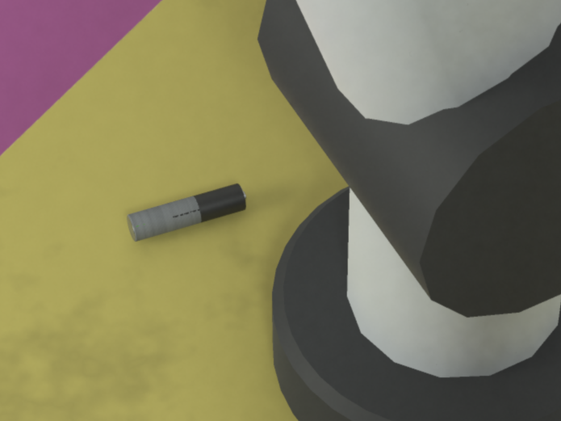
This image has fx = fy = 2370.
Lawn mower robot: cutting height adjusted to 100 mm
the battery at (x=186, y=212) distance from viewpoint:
881 mm
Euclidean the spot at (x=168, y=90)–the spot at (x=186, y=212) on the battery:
72 mm
